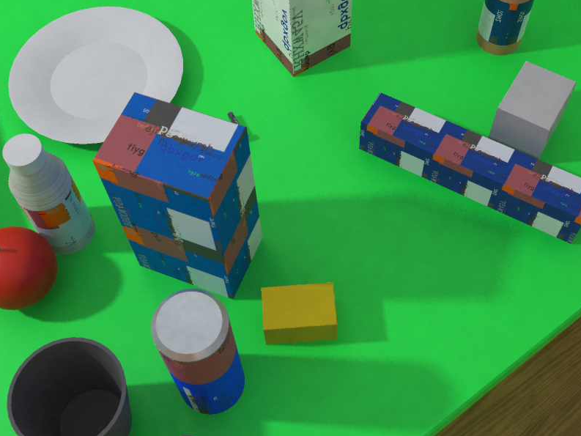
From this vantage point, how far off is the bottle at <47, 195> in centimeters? About 64 cm
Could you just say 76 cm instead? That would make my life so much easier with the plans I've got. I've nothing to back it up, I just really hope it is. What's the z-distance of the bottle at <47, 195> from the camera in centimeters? About 64 cm
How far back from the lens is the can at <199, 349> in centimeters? About 53 cm
